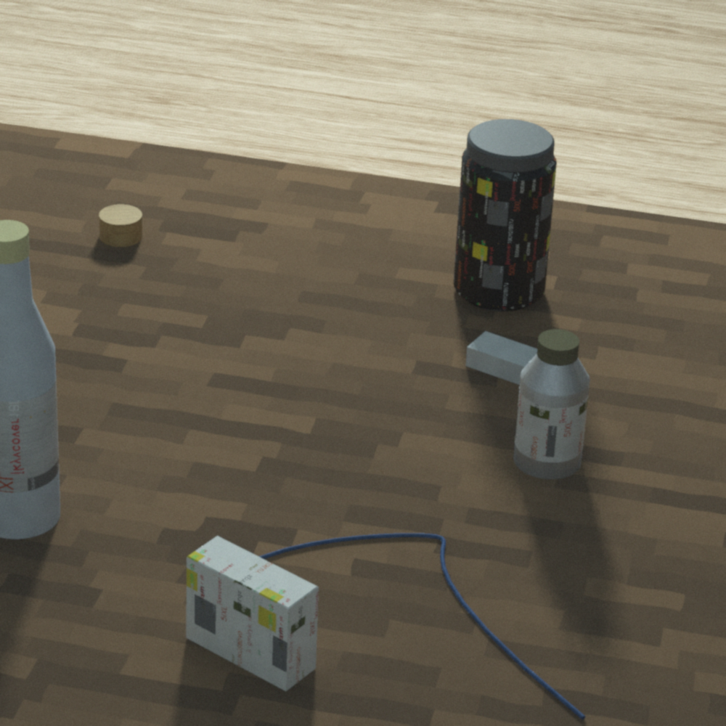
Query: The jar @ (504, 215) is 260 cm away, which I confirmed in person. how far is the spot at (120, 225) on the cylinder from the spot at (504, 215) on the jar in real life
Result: roughly 45 cm
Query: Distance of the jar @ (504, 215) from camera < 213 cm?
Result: no
